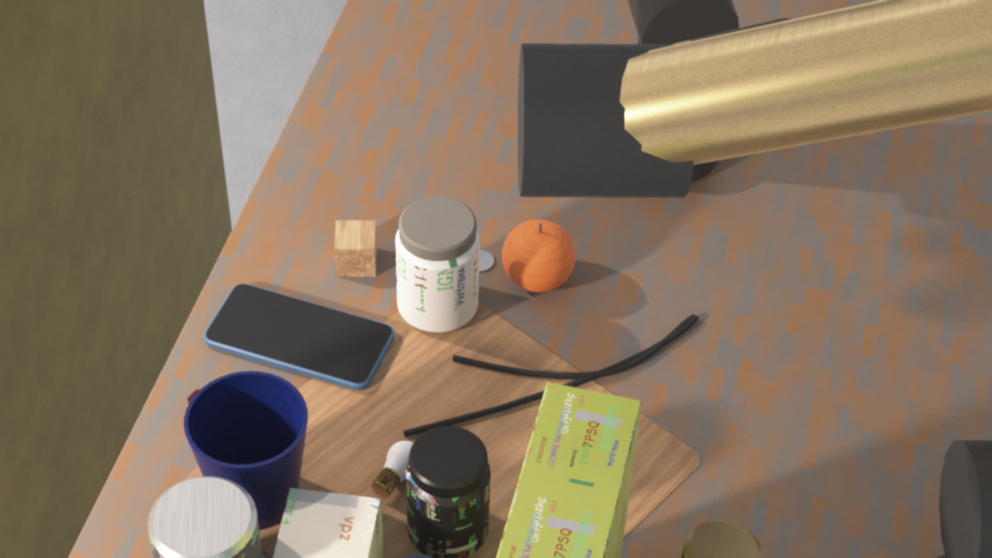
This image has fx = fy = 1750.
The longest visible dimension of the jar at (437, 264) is 0.11 m.
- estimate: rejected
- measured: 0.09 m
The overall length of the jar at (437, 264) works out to 0.09 m.
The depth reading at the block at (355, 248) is 1.17 m.
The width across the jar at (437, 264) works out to 0.05 m.
